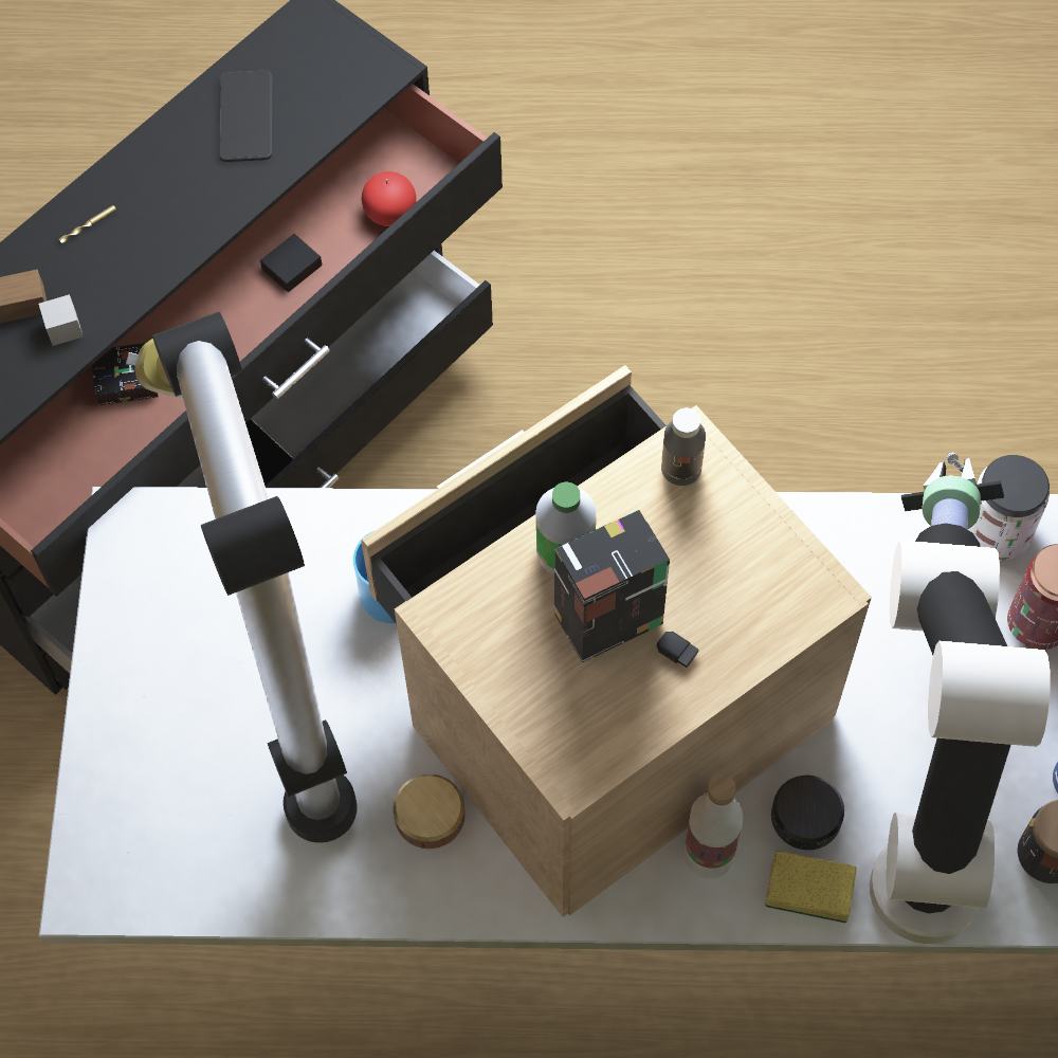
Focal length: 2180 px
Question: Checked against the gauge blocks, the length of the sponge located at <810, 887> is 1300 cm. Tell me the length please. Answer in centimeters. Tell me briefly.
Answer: 1300 cm can't be right. It looks like about 10 cm.

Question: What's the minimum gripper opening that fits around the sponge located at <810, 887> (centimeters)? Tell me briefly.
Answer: 7 cm

